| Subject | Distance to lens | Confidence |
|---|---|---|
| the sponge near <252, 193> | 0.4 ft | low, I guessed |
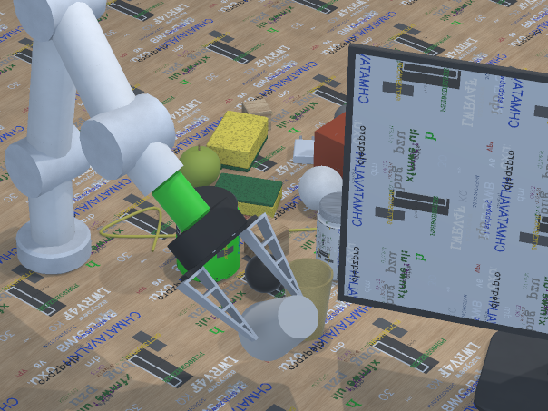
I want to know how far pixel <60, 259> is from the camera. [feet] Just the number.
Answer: 7.8
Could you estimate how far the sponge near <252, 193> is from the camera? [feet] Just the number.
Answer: 8.3
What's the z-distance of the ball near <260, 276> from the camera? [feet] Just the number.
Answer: 7.7
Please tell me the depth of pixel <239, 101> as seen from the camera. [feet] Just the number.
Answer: 9.1
